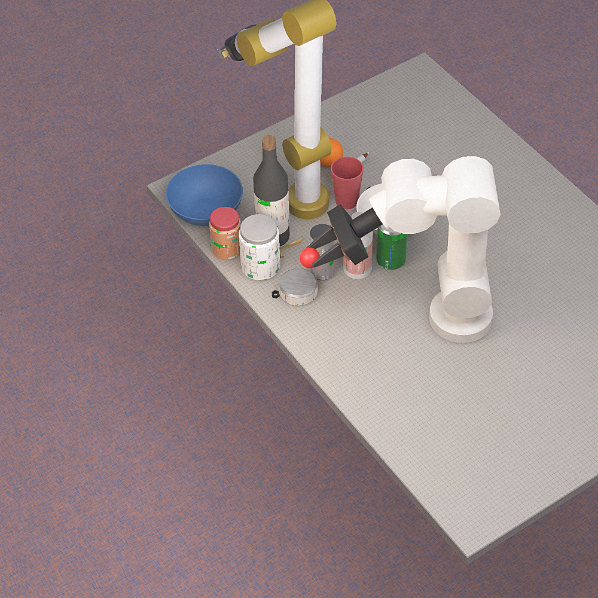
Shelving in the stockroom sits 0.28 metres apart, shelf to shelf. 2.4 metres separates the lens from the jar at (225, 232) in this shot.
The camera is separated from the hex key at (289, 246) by 2.46 metres.
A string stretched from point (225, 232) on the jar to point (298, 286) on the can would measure 0.15 metres.
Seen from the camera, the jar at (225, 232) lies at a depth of 2.4 metres.
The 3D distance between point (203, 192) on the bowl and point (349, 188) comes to 0.26 metres.
